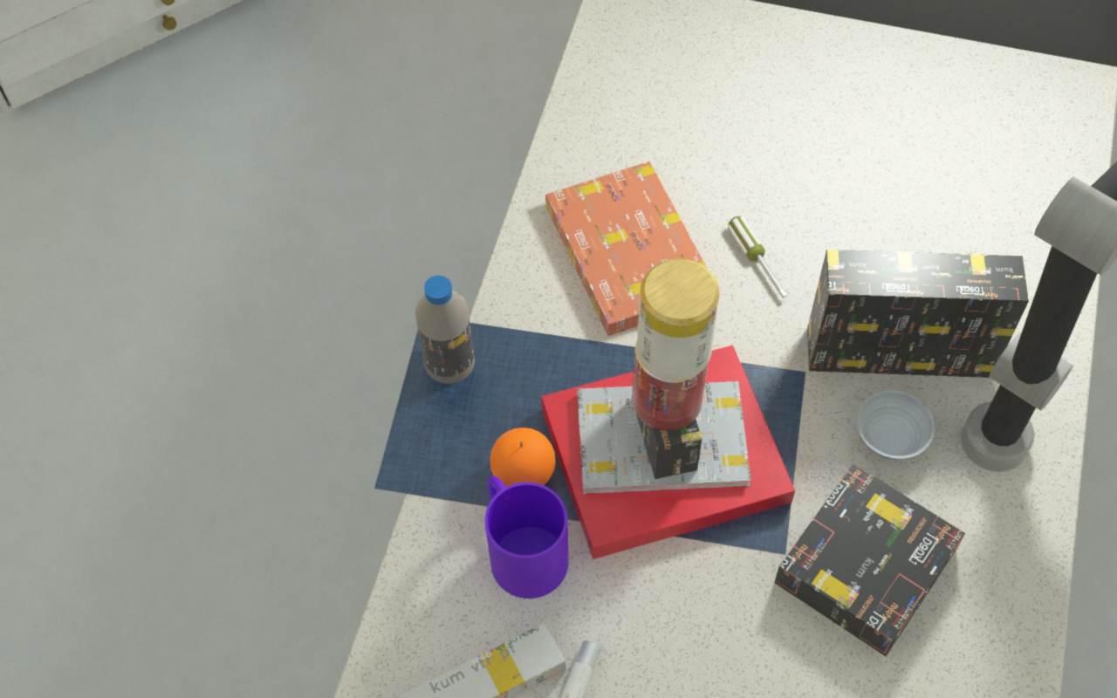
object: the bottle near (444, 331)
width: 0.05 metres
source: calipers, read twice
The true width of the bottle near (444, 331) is 0.05 metres.
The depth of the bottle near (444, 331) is 1.41 metres.
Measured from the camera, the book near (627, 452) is 1.4 metres away.
